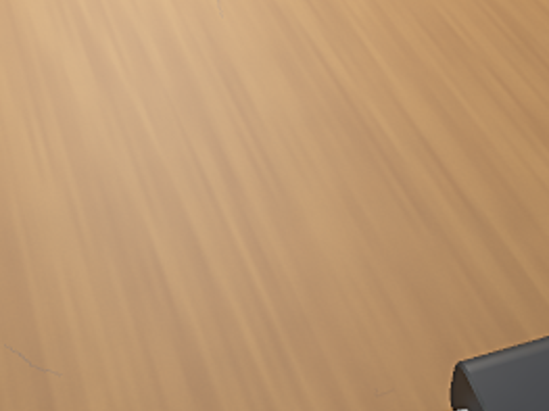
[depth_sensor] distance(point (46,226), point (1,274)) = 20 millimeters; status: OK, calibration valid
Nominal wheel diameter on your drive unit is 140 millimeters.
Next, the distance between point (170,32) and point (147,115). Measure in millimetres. Approx. 45 millimeters.
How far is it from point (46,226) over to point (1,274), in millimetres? 20 millimeters.
